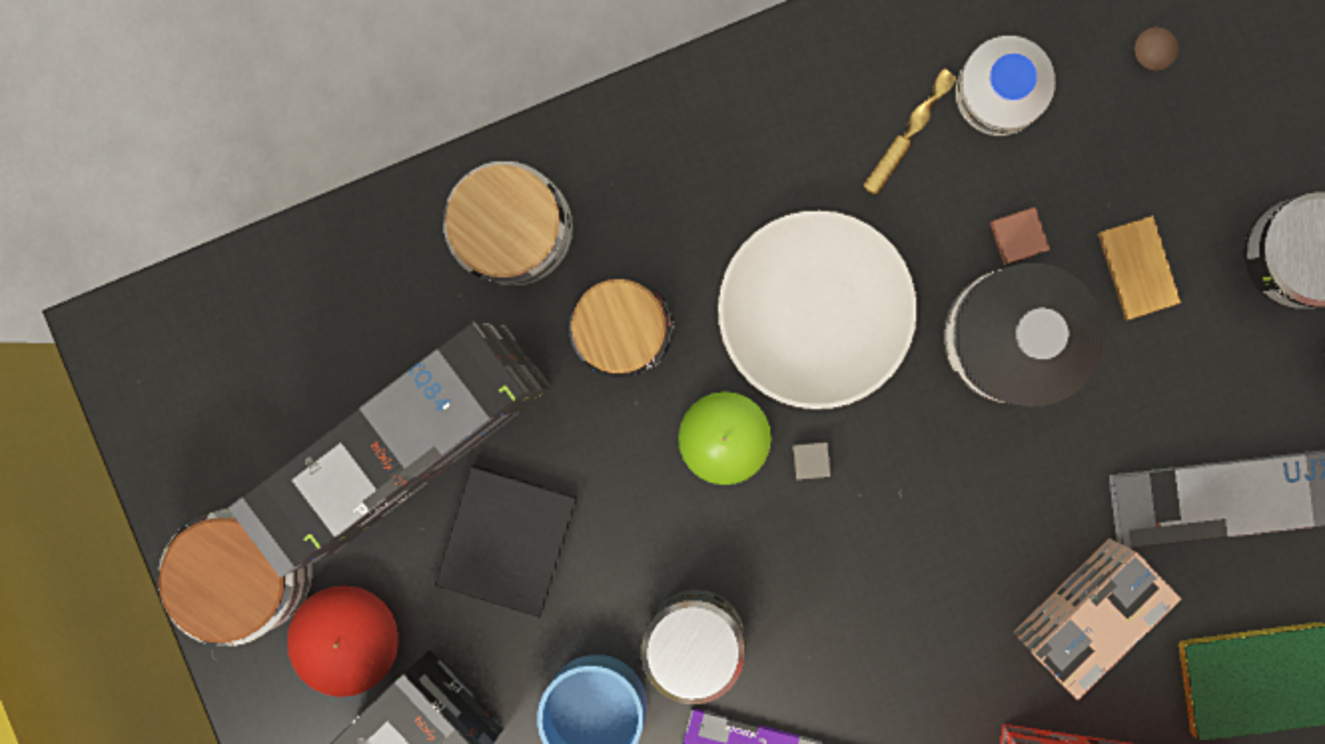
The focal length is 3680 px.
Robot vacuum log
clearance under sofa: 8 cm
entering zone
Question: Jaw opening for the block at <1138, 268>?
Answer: Somewhere near 4 cm.

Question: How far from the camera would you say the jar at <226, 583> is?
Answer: The depth is 234 cm.

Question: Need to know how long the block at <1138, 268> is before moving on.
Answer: I make the block at <1138, 268> about 6 cm.

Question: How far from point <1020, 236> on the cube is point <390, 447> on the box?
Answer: Roughly 49 cm in a straight line.

